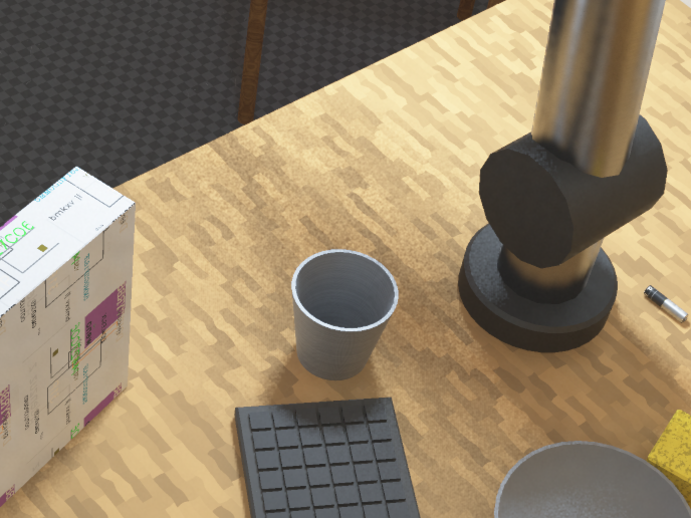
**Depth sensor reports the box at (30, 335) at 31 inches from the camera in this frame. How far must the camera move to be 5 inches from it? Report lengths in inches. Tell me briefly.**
Going by the figure you gave, it's 26 inches.

